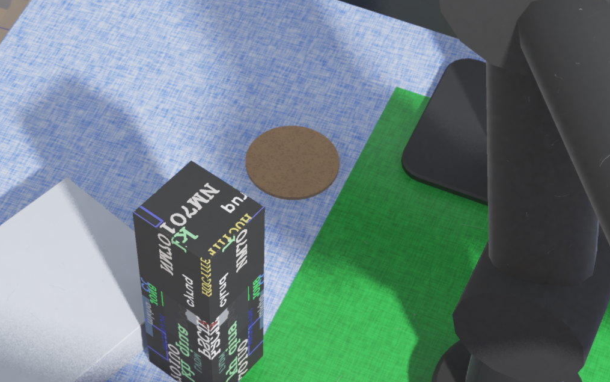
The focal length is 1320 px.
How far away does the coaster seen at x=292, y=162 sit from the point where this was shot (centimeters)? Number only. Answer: 124.3
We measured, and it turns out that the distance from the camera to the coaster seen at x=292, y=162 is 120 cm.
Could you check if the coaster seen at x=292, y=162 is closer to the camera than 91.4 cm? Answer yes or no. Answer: no
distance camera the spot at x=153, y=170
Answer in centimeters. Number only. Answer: 119.4
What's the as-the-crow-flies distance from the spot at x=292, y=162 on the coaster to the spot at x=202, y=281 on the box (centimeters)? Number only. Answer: 30.5
